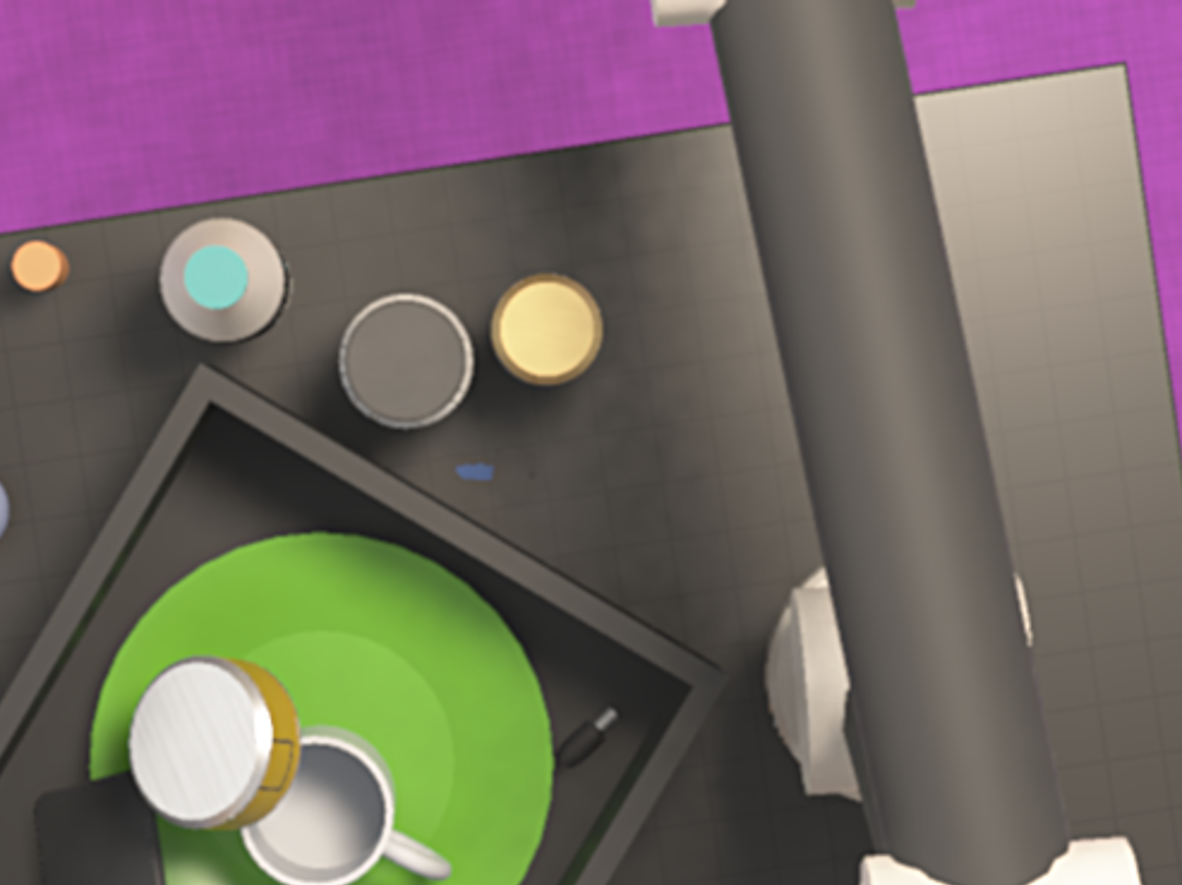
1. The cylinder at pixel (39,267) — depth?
~2.43 m
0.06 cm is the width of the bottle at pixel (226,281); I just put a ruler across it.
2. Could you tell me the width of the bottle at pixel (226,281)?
0.06 cm can't be right. It looks like about 0.06 m.
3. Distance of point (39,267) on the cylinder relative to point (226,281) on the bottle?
~0.16 m
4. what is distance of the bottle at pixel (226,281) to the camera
~2.31 m
